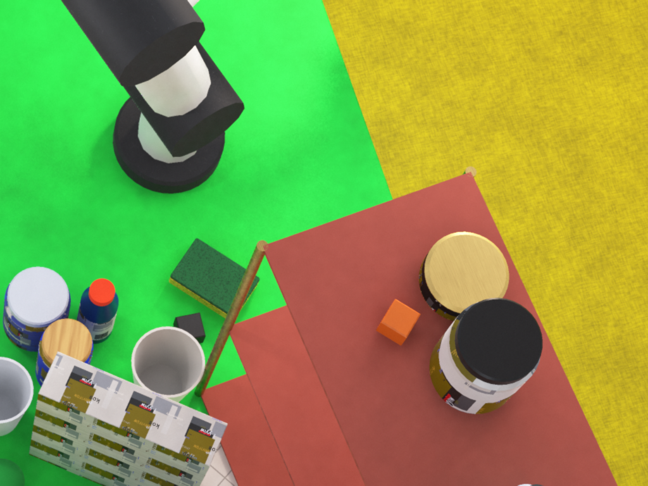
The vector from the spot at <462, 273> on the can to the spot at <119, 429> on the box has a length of 0.45 m.
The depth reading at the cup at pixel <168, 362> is 2.51 m.
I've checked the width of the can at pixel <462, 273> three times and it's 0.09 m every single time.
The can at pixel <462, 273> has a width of 0.09 m.
